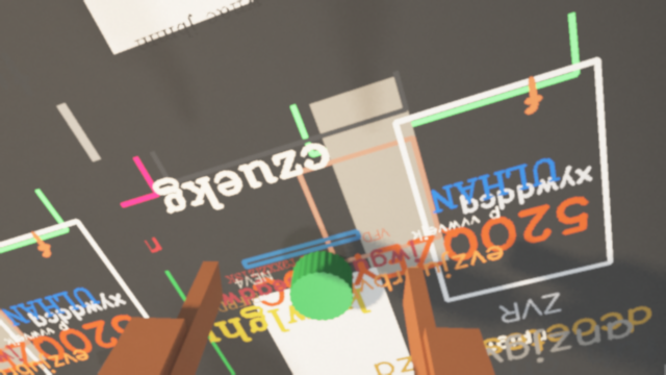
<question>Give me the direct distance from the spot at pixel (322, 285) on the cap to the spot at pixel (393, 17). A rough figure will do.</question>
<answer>12 centimeters.</answer>
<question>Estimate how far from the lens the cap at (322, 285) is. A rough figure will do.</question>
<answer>21 centimeters.</answer>
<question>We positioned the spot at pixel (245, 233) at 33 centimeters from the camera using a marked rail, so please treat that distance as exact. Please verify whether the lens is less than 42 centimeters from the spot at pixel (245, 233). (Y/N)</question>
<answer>Y.</answer>
